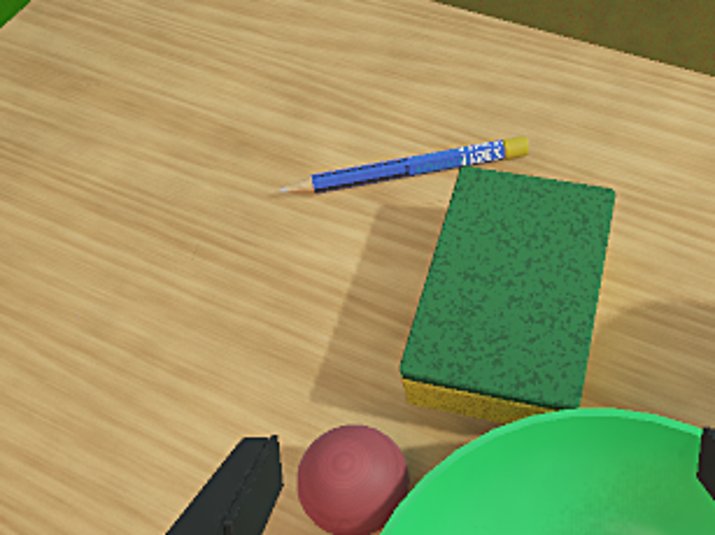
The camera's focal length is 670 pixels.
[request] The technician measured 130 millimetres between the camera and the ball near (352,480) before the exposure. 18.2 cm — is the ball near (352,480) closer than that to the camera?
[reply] Yes.
